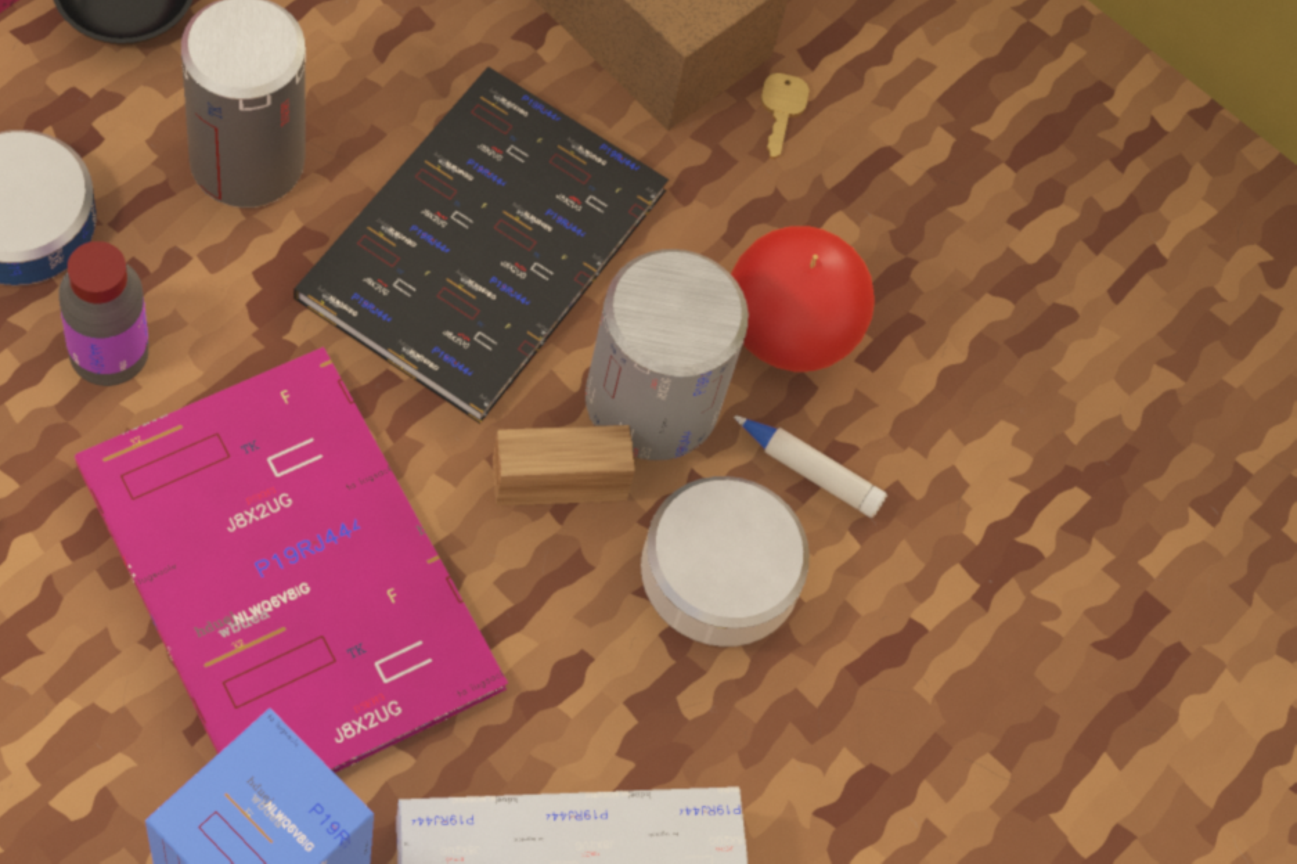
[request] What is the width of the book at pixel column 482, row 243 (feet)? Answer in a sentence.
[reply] It's about 0.4 ft across.
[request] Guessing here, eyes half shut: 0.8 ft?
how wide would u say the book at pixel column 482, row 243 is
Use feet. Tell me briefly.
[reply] 0.4 ft, roughly.
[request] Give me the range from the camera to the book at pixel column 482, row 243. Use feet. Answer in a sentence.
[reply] I'd estimate 4.6 ft.
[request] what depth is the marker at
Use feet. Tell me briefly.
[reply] Estimated at 4.4 ft.
